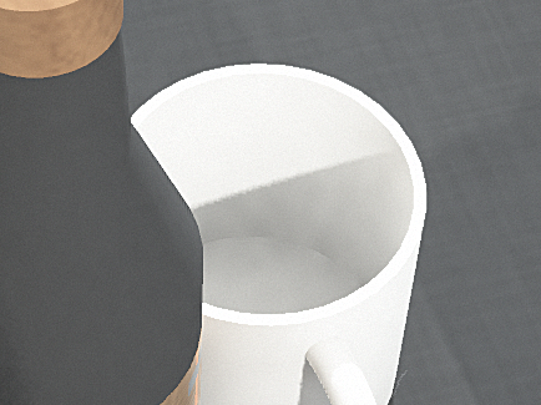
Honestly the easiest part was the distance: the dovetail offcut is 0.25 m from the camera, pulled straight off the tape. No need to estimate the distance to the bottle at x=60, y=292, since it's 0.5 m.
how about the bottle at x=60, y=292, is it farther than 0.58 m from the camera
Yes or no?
No
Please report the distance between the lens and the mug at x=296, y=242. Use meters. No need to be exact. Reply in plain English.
Depth: 0.76 m.
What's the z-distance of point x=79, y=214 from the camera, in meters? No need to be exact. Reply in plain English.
0.49 m.
